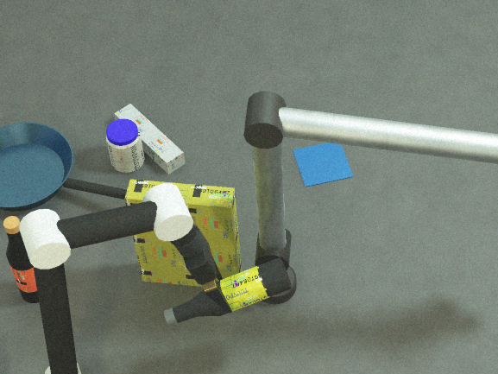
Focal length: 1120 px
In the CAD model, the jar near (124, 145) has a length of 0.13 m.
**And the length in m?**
0.13 m.

